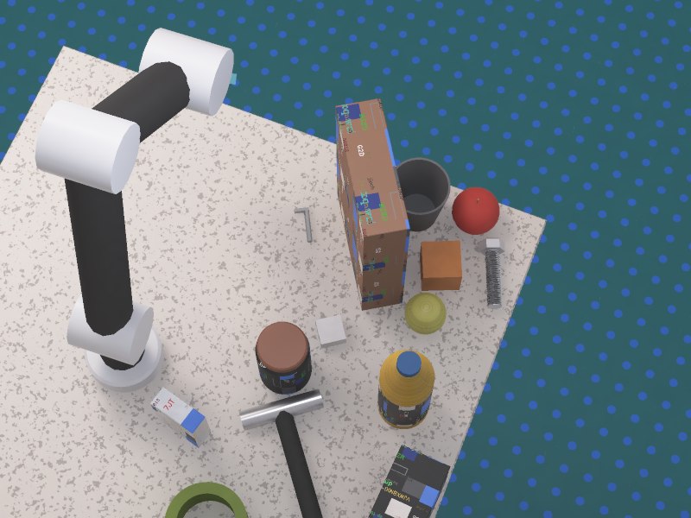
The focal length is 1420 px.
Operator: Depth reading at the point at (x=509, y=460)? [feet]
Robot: 9 feet.
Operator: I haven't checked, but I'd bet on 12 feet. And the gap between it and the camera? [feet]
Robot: 9 feet.
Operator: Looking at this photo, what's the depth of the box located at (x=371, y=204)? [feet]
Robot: 6 feet.
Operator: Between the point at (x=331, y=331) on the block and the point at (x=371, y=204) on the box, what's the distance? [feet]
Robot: 1 foot.
